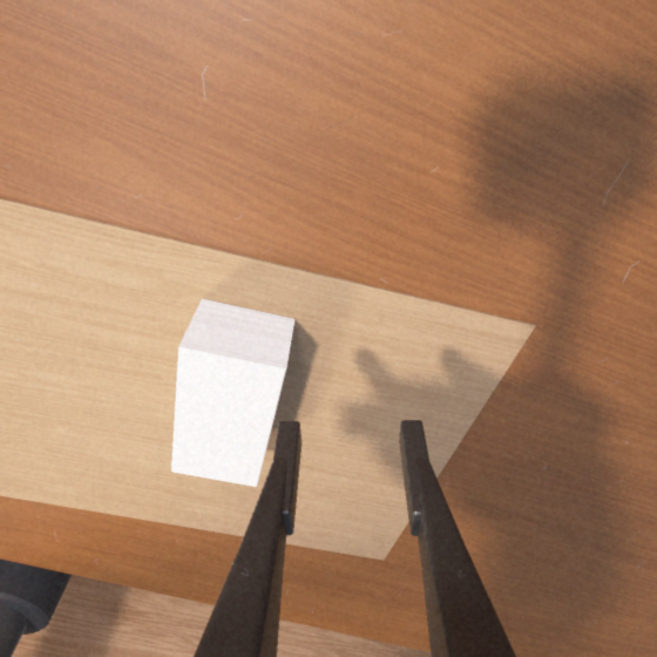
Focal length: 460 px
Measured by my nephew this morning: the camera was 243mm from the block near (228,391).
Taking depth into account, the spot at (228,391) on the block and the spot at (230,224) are 87mm apart.
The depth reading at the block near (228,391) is 243mm.
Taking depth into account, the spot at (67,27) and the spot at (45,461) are 306mm apart.
